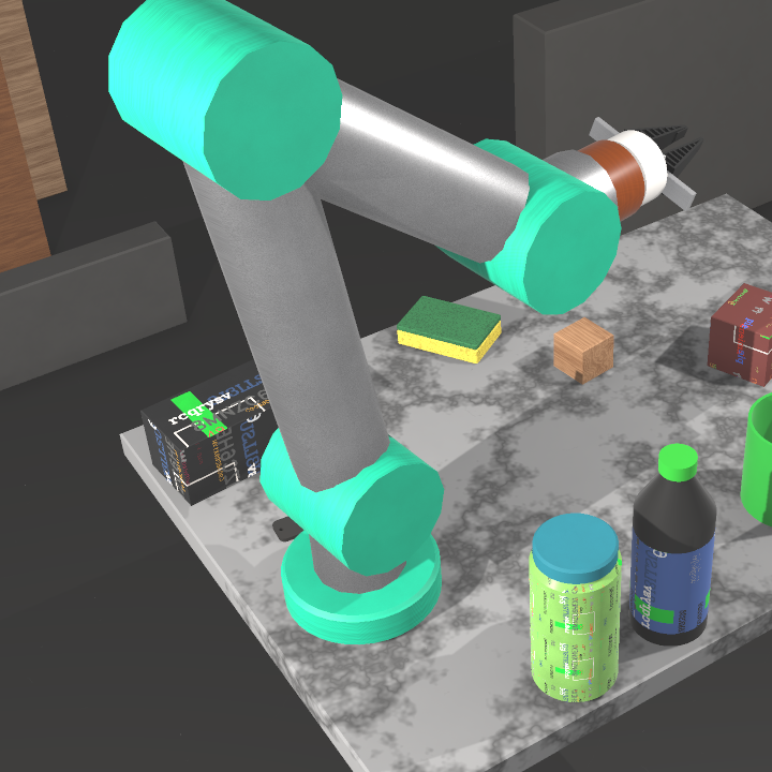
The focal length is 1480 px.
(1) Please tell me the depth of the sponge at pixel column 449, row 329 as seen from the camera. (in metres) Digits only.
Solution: 1.54
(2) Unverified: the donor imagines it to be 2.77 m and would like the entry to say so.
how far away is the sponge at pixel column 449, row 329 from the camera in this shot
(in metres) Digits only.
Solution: 1.54
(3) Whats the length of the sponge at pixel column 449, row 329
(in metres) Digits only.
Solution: 0.1
